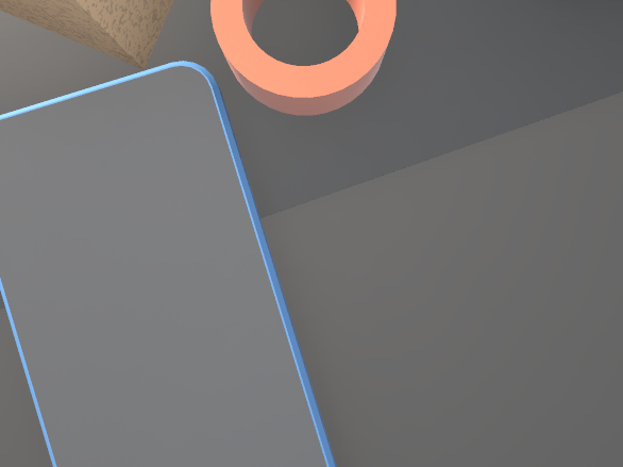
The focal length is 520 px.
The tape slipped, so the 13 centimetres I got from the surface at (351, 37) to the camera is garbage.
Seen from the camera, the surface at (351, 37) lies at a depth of 15 centimetres.
